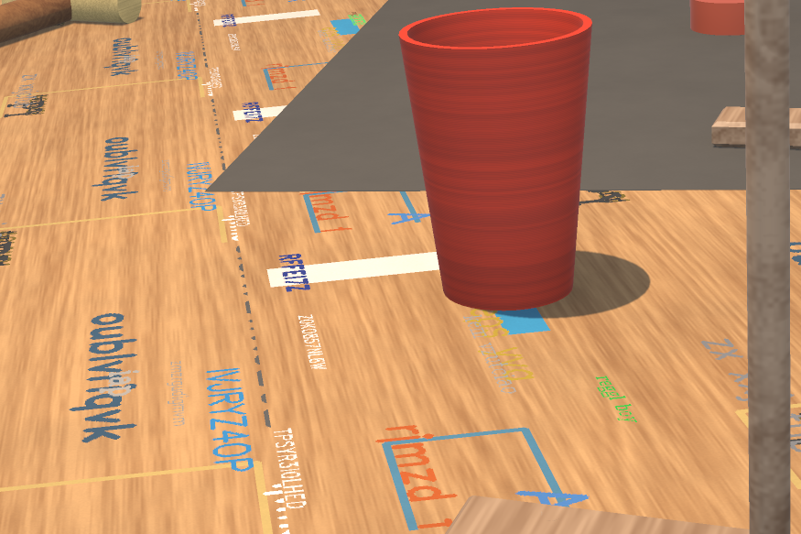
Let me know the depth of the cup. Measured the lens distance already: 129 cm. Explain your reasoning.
Depth = 129.0 cm (as stated)
So the depth is 129.0 cm.
